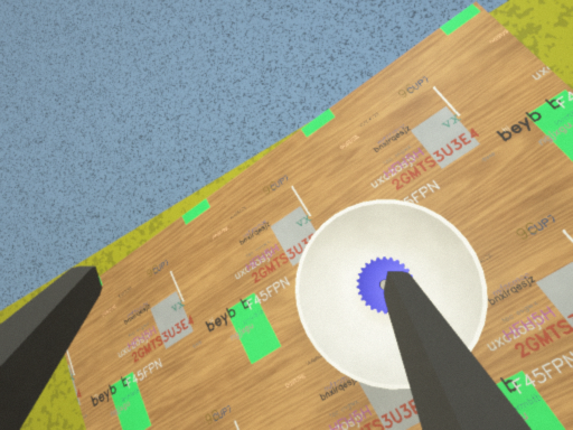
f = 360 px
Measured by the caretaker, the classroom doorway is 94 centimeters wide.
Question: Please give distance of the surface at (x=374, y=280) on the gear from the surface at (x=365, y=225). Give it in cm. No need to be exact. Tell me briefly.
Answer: 5 centimeters or so.

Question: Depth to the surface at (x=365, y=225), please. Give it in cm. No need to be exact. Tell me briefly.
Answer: Somewhere near 32 centimeters.

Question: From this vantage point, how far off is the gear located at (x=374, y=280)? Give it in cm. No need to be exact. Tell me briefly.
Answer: Depth: 32 centimeters.

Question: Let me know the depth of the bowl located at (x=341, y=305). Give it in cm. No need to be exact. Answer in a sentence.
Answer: The camera is 33 centimeters from the bowl located at (x=341, y=305).

